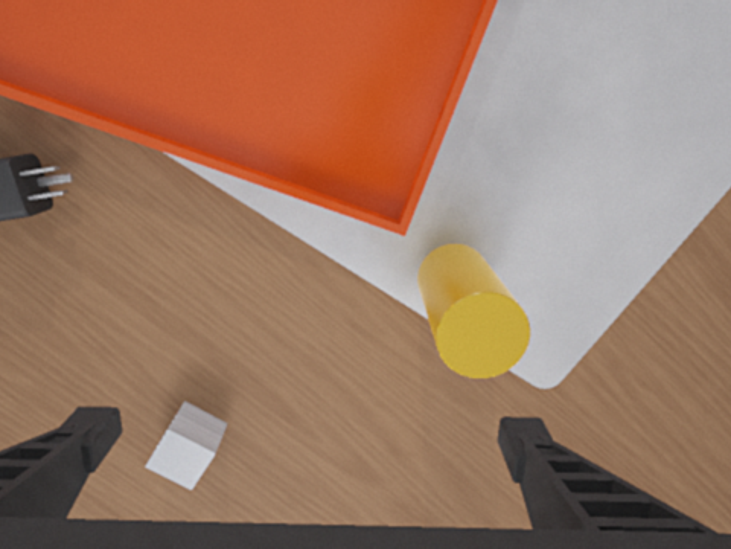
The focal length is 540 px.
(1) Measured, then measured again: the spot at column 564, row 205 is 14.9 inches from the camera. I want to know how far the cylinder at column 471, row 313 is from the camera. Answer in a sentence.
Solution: The distance between the lens and the cylinder at column 471, row 313 is 11.5 inches.
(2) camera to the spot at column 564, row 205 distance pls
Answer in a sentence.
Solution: Along the camera's viewing axis, the spot at column 564, row 205 is 14.9 inches out.
